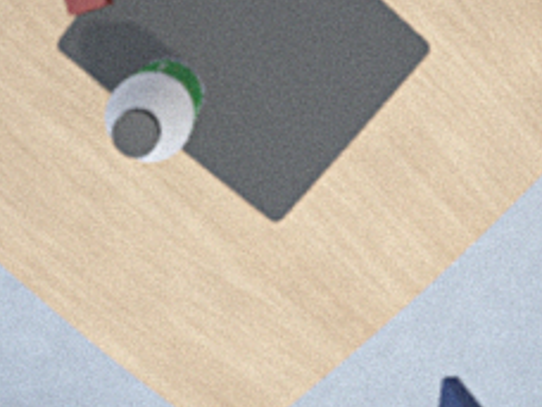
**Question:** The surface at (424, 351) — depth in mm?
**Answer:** ~1553 millimetres

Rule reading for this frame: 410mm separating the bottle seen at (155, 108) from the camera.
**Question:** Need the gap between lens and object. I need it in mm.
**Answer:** 410 millimetres

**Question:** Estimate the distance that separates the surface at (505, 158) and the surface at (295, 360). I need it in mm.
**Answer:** ~288 millimetres

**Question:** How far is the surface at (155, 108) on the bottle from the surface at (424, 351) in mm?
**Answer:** ~1313 millimetres

